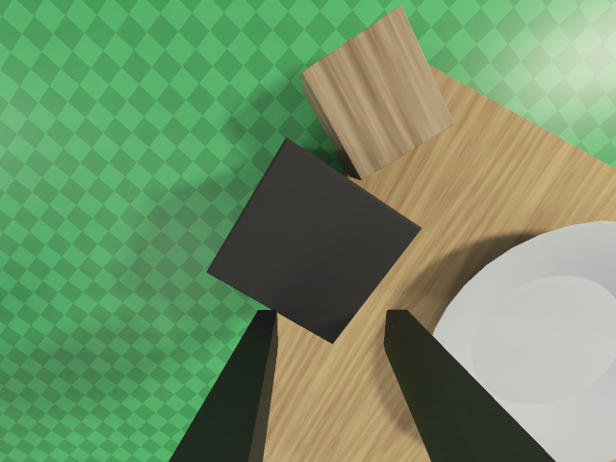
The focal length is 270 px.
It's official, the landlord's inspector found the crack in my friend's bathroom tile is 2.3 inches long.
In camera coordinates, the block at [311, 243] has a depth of 3.7 inches.
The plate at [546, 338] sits 6.4 inches from the camera.
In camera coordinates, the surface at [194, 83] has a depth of 5.2 inches.
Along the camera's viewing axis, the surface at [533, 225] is 5.9 inches out.
